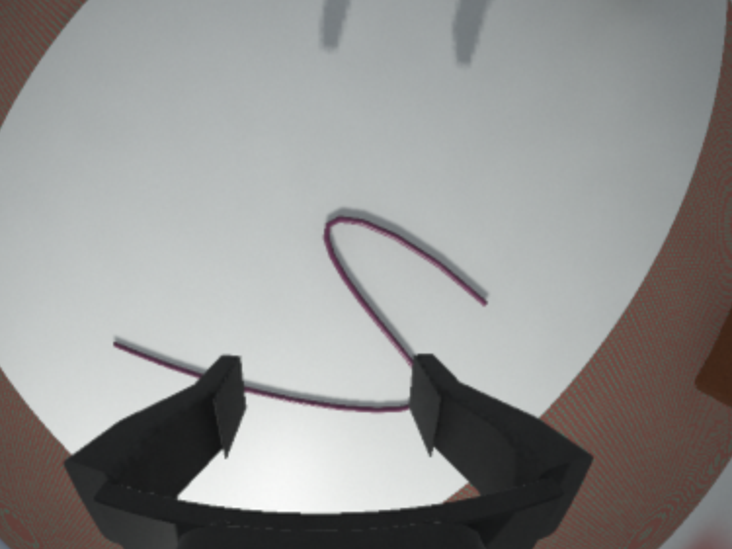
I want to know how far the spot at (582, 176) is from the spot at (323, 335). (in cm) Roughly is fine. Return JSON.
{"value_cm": 23}

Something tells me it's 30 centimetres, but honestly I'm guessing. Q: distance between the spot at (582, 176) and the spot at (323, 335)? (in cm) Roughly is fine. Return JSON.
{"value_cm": 23}

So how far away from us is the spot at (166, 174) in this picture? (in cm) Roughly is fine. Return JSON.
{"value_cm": 19}

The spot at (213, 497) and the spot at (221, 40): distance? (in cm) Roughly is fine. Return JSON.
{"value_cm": 37}

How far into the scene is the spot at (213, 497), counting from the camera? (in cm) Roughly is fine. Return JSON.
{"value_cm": 23}

